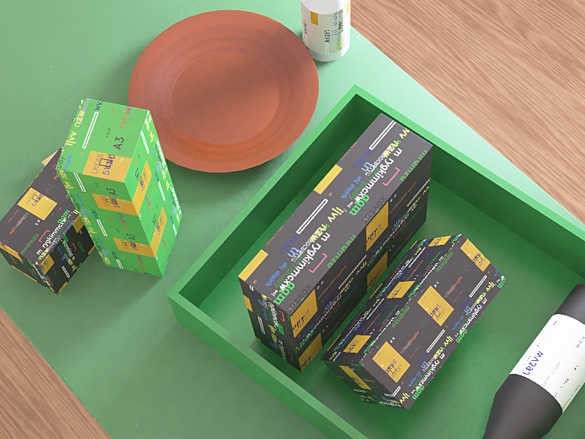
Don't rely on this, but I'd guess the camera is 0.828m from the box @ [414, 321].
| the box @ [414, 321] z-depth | 0.965m. |
